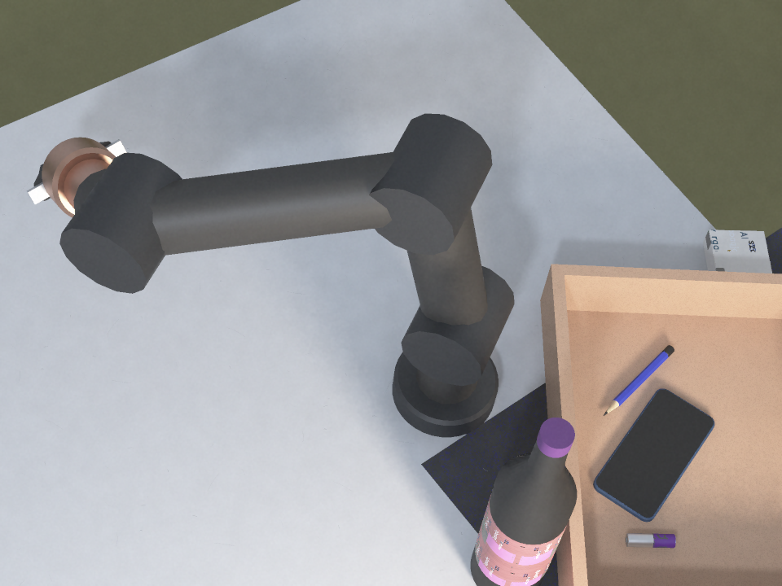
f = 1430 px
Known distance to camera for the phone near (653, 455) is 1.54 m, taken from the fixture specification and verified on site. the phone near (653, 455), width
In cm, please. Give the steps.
Distance ≈ 154.0 cm, as given
Endpoints: (625, 435), (683, 473)
Span in pixels = √((683 - 625)² + (473 - 435)²) = 69 px
Real span = distance · span in pixels / focal length = 154.0 · 69 / 1430 = 7.4 cm
